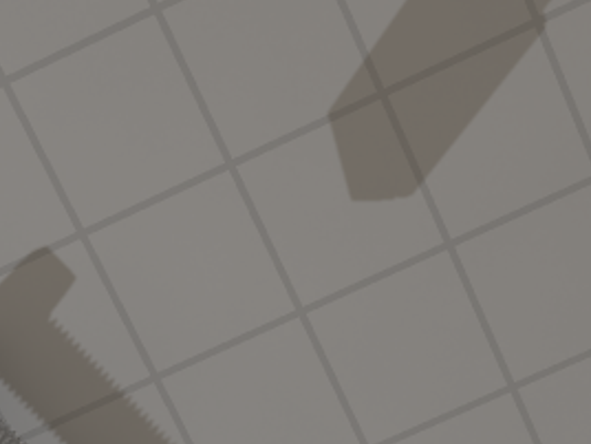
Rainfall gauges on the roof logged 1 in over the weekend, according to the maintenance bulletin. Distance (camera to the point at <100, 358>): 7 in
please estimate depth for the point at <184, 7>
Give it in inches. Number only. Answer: 6.7
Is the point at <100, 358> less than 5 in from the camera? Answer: No.
